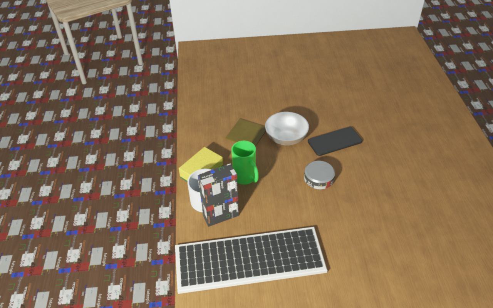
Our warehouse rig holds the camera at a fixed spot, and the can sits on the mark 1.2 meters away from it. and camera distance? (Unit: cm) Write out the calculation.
Distance from the camera = 120.0 cm, as given
Answer: 120.0 cm
